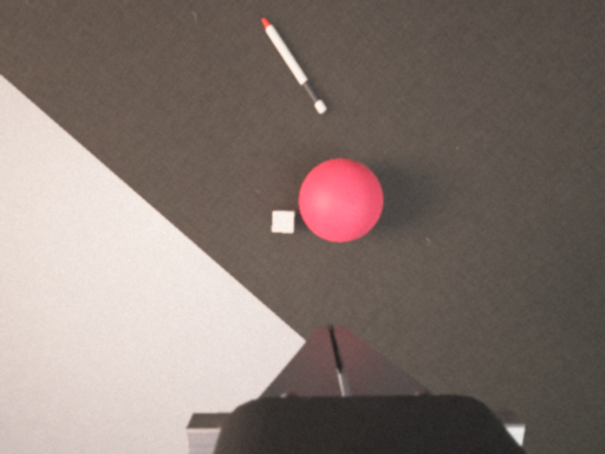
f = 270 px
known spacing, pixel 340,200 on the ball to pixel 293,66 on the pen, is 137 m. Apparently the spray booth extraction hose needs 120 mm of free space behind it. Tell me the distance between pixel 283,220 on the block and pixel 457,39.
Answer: Approximately 226 mm.
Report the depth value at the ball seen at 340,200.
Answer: Approximately 196 mm.
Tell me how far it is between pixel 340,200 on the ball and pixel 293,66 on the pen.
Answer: That 137 m doesn't fit this picture. I'd estimate 137 mm.
